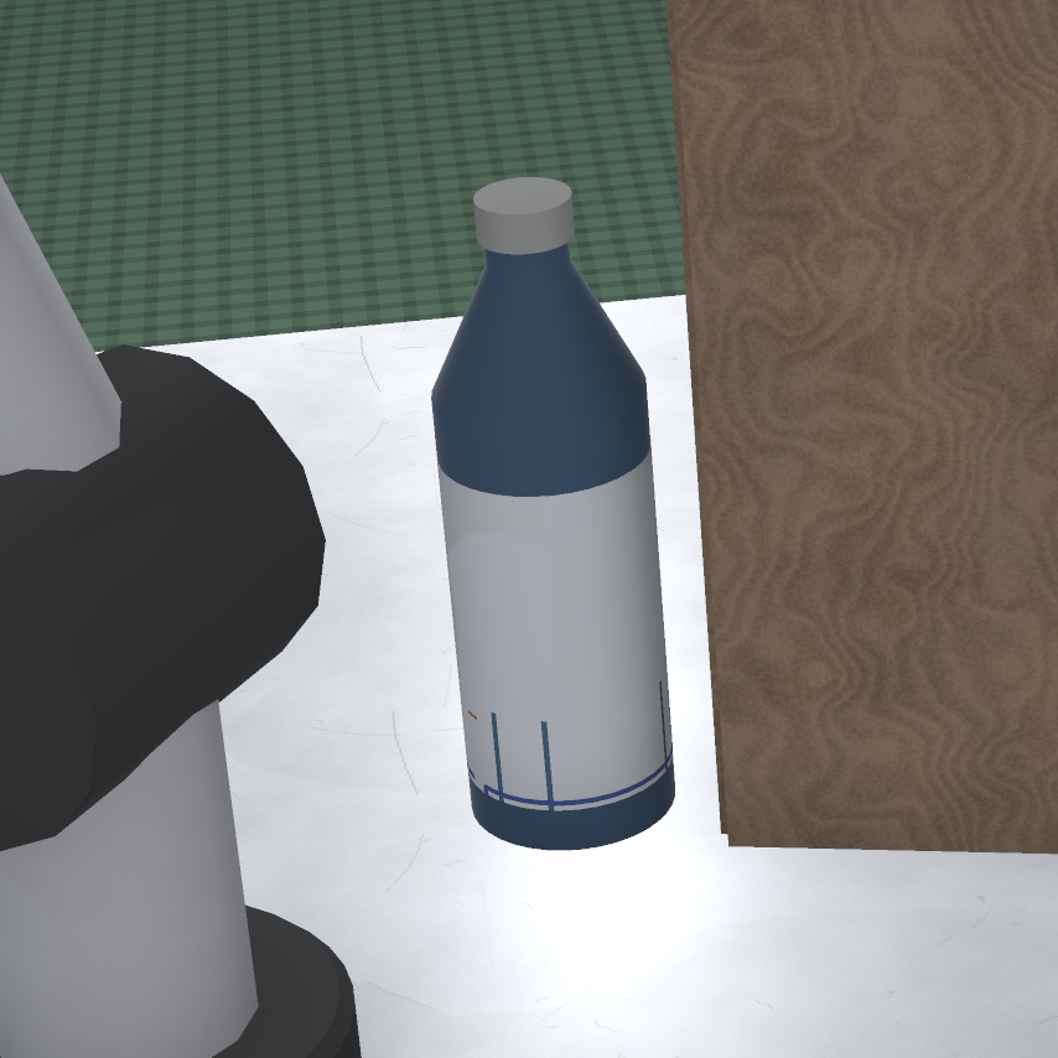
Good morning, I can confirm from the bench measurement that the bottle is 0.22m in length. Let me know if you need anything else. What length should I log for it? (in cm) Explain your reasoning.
Physical span = 22.0 cm (from the question)
There's nothing to calculate: the length is 22.0 cm.
